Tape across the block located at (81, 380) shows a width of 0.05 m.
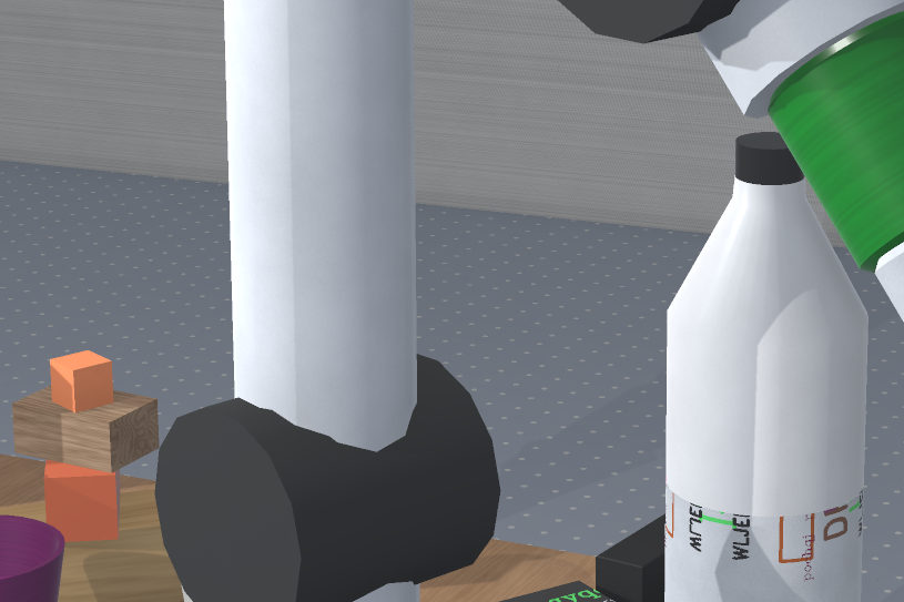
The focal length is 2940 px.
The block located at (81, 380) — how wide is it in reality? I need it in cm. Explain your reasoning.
Physical size ≈ 5.0 cm (your figure)
There's nothing to calculate: the width is 5.0 cm.
